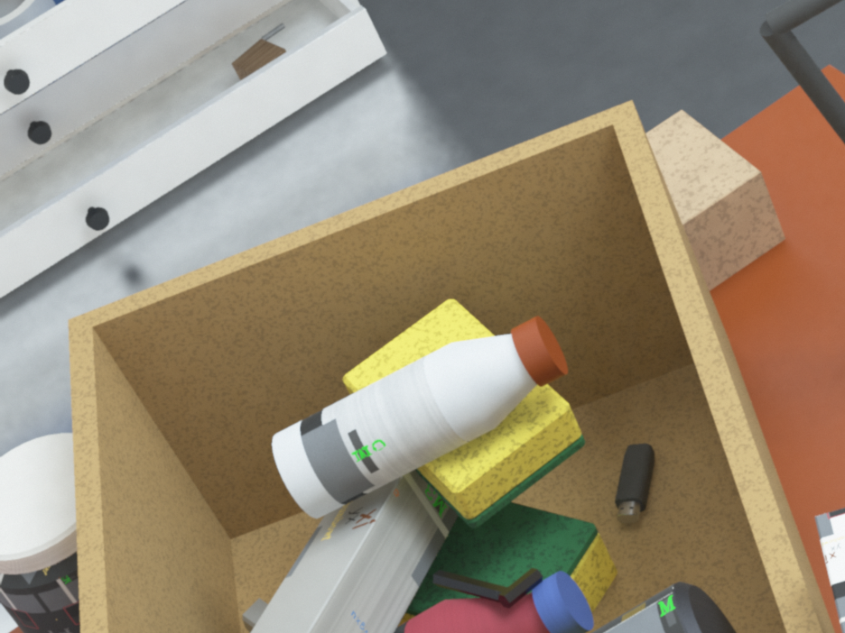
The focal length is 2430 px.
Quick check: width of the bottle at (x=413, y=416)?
43 mm
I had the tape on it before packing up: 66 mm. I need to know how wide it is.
66 mm
